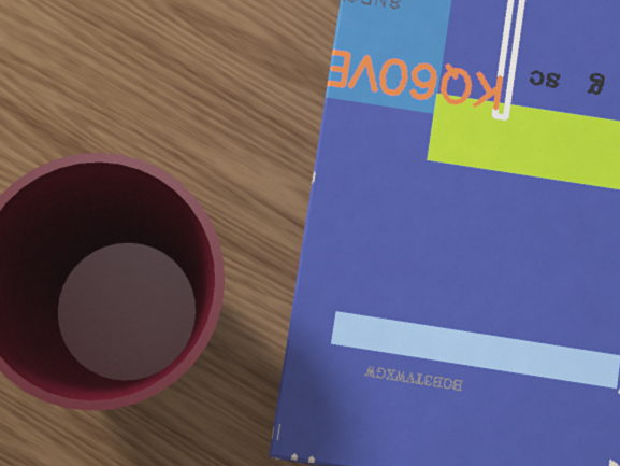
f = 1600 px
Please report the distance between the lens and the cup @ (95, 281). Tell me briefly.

The camera depth at the cup @ (95, 281) is 584 mm.

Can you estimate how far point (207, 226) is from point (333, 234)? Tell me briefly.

The 3D distance between point (333, 234) and point (207, 226) comes to 56 mm.

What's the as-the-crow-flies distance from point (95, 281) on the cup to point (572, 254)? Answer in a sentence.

The 3D distance between point (95, 281) on the cup and point (572, 254) comes to 173 mm.

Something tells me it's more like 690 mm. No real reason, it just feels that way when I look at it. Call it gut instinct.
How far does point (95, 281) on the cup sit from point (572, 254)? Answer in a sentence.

The distance from point (95, 281) on the cup to point (572, 254) is 173 mm.

